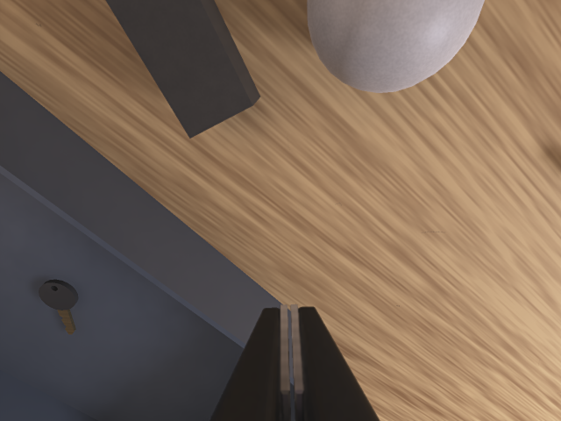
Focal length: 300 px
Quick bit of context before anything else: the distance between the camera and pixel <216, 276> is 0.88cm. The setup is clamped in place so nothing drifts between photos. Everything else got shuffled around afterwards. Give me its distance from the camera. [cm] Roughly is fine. It looks closer to 16cm, so I'd double-check that 0.88cm.
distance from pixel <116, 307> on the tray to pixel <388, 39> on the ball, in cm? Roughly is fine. About 20cm
